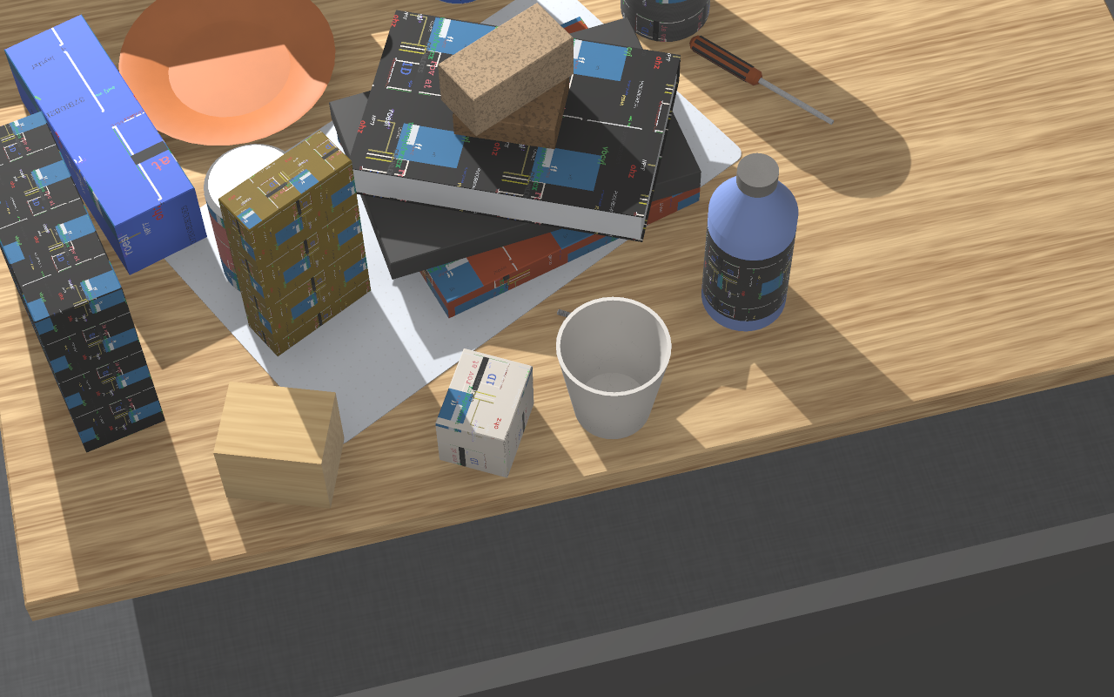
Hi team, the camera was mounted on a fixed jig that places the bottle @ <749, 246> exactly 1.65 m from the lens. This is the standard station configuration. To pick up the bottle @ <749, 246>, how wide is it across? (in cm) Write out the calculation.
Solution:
Depth ≈ 165.0 cm (given)
Opposite edges: (705, 238), (793, 246)
Apparent span = √((793 − 705)² + (246 − 238)²) = 88 px
Focal length ≈ 2240 px
Real span = depth × apparent span / focal length = 165.0 × 88 / 2240 = 6.5 cm
